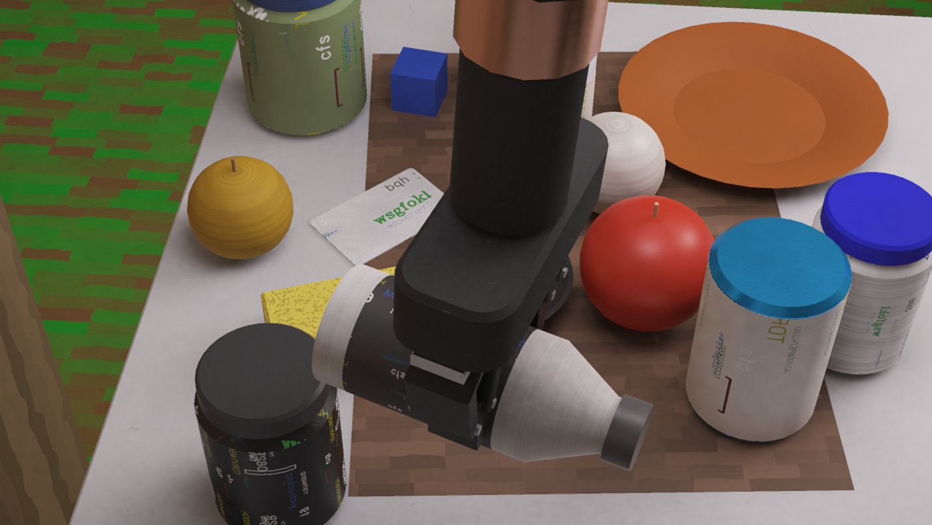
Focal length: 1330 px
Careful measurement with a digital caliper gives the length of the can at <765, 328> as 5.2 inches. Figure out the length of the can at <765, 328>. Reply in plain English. The span of the can at <765, 328> along its longest direction is 5.2 inches.
